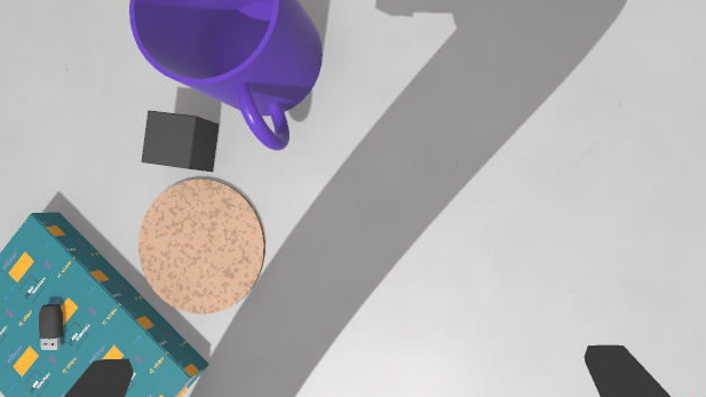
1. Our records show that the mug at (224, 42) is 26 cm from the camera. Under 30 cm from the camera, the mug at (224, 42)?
yes
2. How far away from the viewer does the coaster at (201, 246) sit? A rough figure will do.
~26 cm
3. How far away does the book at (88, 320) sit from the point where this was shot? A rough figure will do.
~25 cm
